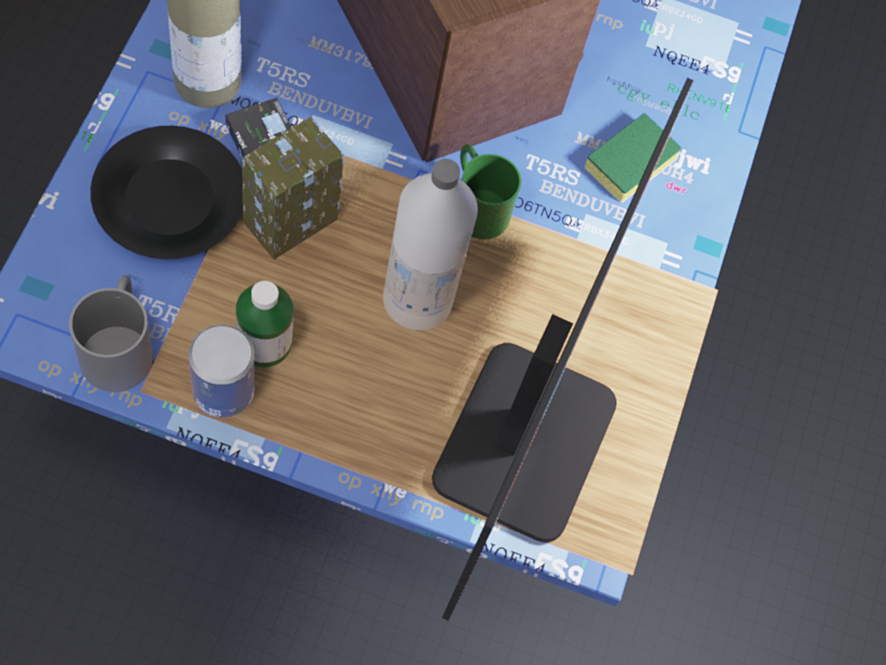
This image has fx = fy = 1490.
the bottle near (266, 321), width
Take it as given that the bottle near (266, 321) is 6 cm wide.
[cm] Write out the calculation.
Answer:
Physical span = 6.0 cm (given)
No estimate is needed, so the answer is 6.0 cm.
